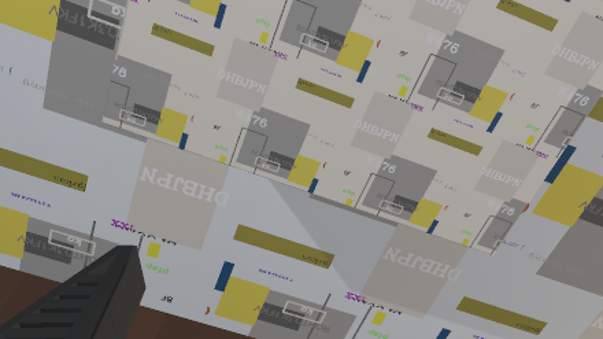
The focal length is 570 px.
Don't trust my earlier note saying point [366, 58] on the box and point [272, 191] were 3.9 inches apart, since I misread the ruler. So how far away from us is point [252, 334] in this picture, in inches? about 16.6 inches
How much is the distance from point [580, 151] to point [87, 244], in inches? about 12.6 inches
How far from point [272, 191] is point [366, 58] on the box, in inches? about 6.4 inches
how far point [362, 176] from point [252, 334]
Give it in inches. about 9 inches
